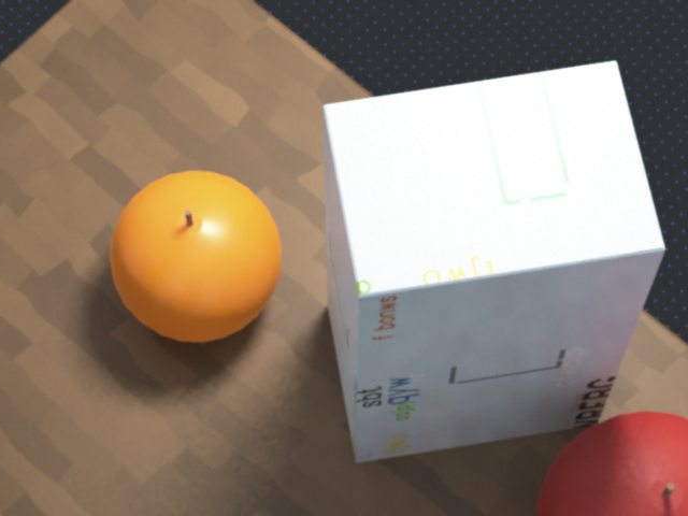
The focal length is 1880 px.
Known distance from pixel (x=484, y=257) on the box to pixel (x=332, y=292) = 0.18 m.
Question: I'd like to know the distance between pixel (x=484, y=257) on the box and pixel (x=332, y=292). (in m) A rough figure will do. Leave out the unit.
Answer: 0.18

